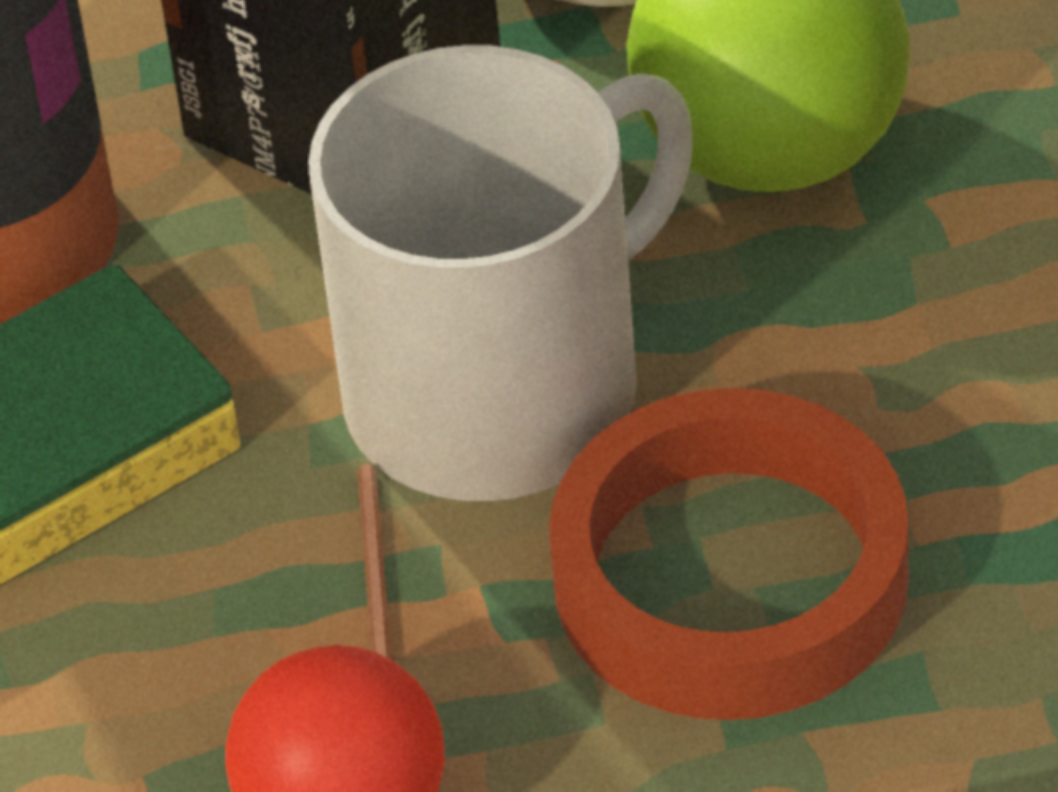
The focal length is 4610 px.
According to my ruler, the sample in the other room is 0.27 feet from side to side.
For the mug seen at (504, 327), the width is 0.3 feet.
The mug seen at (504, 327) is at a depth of 4.1 feet.
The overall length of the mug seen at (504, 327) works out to 0.4 feet.
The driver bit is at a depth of 4.2 feet.
